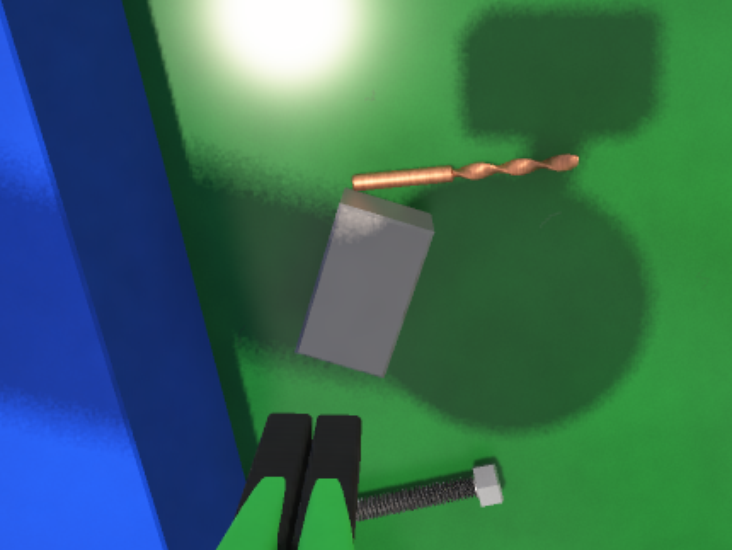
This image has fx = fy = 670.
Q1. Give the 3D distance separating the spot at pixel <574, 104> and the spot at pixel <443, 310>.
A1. 3 inches

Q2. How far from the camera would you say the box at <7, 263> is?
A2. 6 inches

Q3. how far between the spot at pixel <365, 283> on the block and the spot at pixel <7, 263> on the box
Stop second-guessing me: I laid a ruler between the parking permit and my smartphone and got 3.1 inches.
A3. 4 inches

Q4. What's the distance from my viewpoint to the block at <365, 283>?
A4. 8 inches

